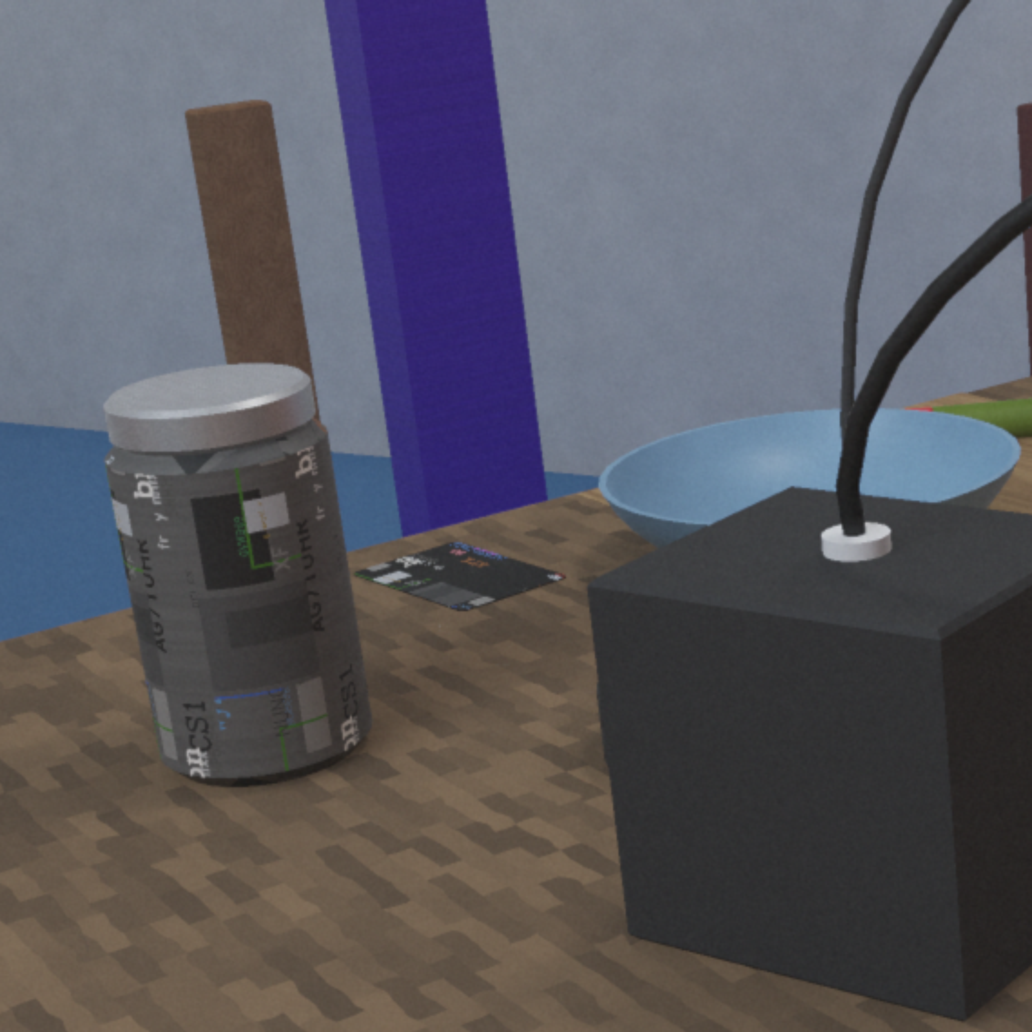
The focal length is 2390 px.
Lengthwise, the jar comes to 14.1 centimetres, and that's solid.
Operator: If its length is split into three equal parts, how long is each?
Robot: 4.7 centimetres.
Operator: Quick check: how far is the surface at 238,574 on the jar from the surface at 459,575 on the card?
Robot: About 23.8 centimetres.
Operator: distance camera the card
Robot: About 102.1 centimetres.
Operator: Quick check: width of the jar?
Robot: About 7.1 centimetres.
